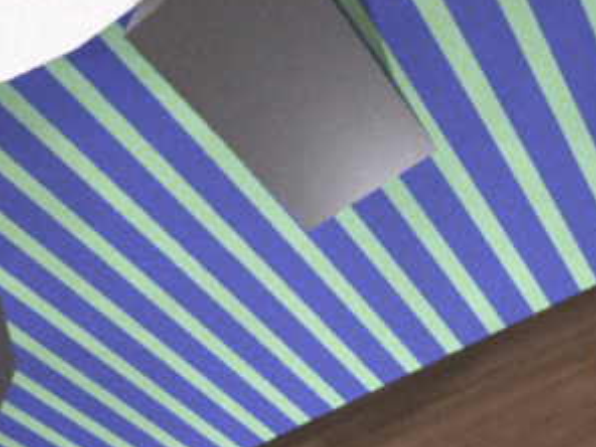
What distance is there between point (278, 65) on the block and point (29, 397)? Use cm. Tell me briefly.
Looks like 22.7 cm.
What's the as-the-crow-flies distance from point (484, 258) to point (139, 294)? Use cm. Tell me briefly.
roughly 14.9 cm
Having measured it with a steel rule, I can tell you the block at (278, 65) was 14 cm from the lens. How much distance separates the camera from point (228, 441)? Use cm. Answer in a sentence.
The depth is 30.9 cm.
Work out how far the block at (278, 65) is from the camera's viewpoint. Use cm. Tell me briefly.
From what you told me, 14 cm.
